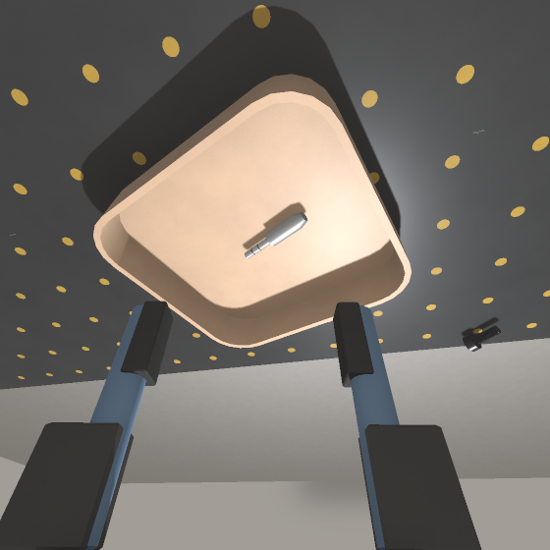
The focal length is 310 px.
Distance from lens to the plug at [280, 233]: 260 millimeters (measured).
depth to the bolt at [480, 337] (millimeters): 359
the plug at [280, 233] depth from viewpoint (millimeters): 260
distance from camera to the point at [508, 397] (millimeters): 2148
